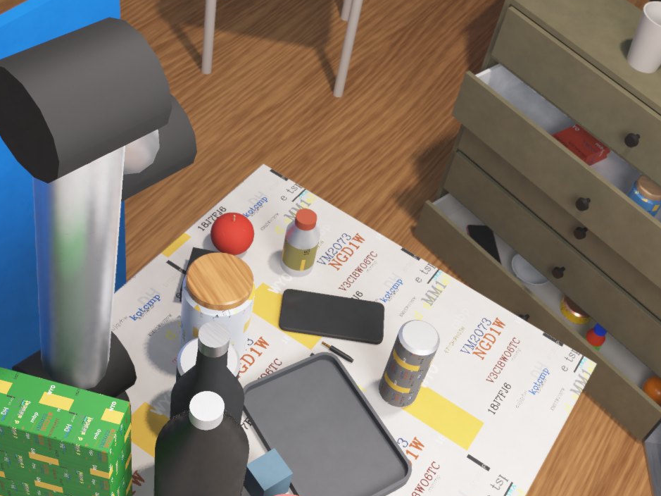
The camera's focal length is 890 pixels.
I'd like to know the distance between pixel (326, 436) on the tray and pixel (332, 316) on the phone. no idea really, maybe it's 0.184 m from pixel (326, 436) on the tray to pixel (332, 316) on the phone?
Approximately 0.186 m.
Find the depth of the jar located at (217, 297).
Approximately 1.075 m.
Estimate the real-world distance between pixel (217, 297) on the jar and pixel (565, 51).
Approximately 0.994 m.
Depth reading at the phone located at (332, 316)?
Approximately 1.253 m.
